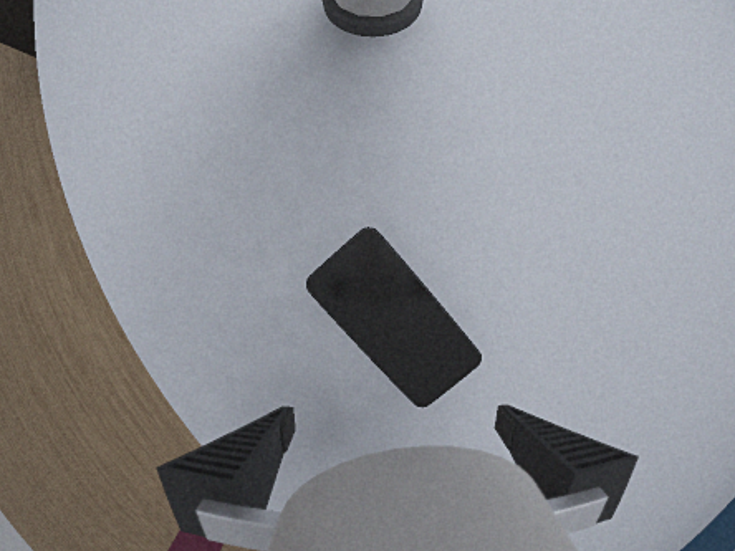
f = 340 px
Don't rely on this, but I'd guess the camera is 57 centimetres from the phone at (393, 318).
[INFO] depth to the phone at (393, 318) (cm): 26.4
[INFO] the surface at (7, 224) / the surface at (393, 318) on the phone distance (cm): 184.6
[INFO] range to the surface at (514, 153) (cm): 25.4
